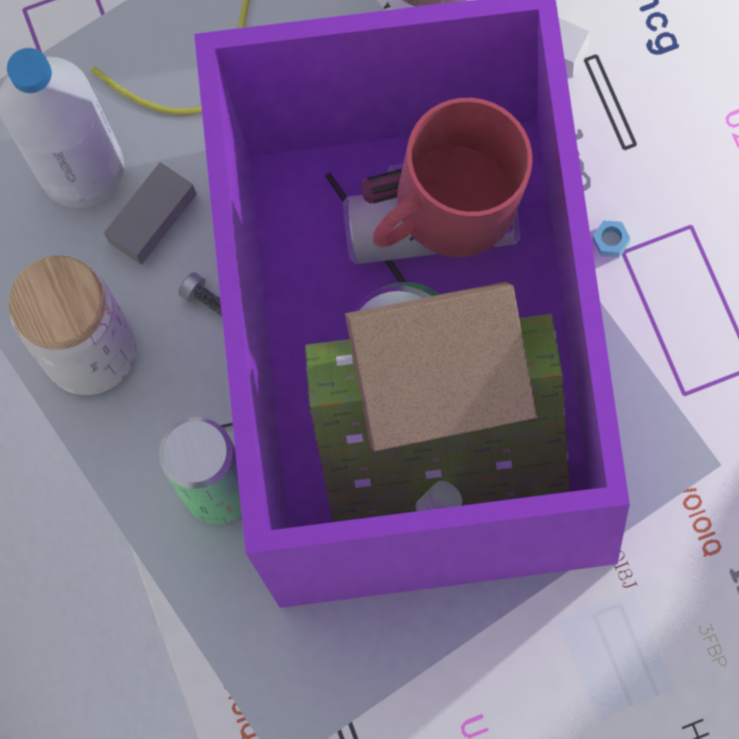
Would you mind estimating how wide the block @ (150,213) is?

0.04 metres

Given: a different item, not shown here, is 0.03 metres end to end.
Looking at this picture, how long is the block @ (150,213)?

0.08 metres

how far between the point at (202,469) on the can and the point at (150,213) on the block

0.26 metres

